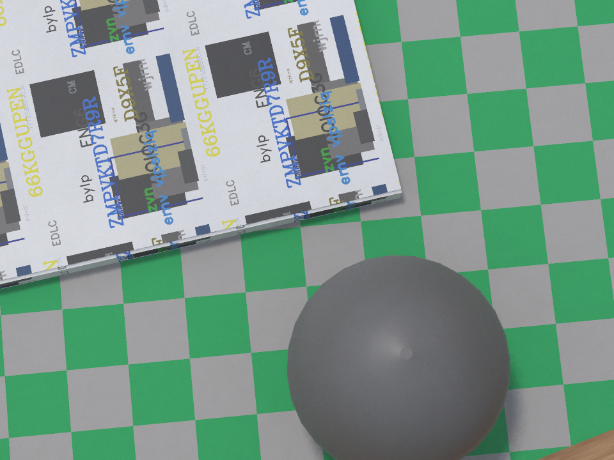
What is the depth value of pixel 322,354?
50.2 centimetres.
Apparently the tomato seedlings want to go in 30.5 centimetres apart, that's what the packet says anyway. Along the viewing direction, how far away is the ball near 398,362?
49.2 centimetres.
